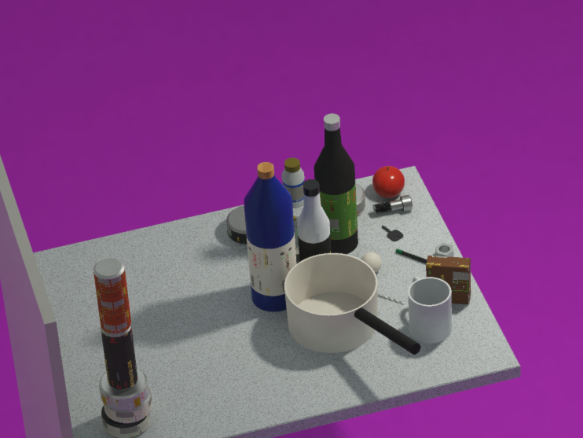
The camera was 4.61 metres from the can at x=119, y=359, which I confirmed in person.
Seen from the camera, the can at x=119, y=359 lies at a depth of 4.61 metres.
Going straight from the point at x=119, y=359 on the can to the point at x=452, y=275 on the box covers 0.67 metres.
